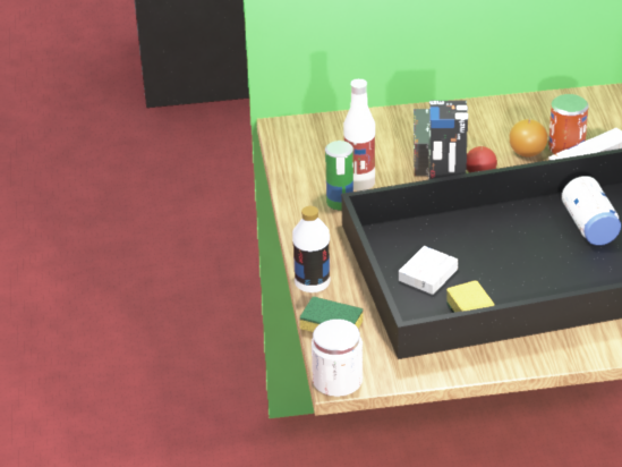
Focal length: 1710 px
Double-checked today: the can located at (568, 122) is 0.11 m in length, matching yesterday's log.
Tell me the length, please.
0.11 m.
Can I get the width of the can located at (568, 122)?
0.07 m.
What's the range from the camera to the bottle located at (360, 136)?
3.33 m.
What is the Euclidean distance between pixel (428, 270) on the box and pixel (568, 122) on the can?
0.49 m.
